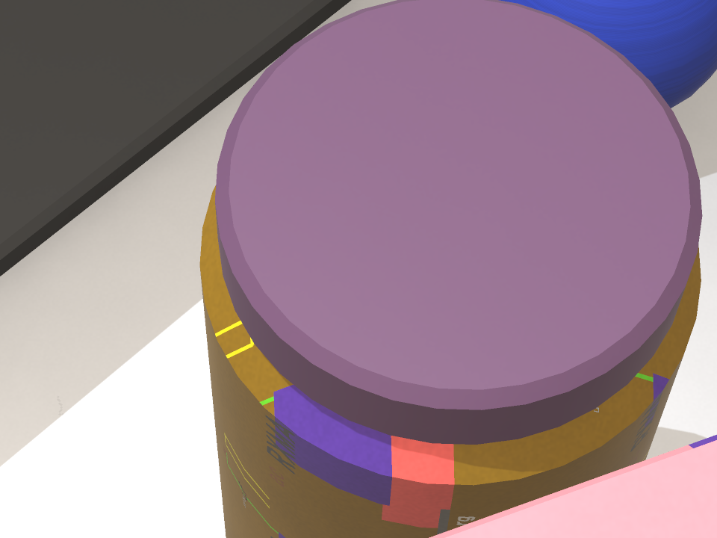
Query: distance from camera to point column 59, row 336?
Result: 43 centimetres.
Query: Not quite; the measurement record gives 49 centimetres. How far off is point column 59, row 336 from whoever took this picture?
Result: Based on your figure, 49 centimetres.
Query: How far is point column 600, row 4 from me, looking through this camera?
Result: 46.6 centimetres.
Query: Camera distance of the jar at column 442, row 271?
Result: The depth is 30.6 centimetres.
